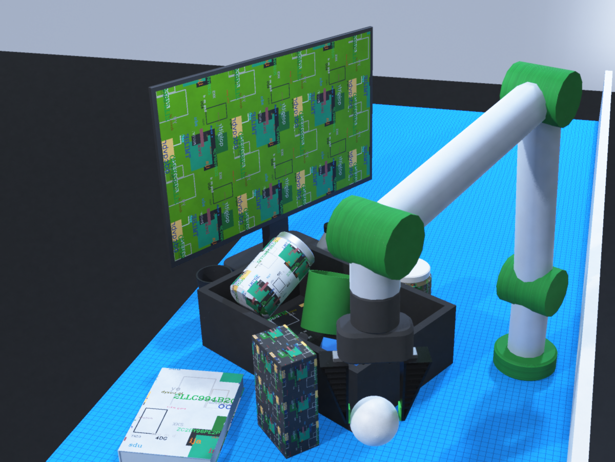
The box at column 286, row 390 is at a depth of 1.246 m.
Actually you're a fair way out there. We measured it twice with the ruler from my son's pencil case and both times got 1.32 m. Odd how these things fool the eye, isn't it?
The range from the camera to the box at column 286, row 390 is 1.32 m.
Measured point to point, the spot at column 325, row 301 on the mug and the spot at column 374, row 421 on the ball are 0.417 m apart.
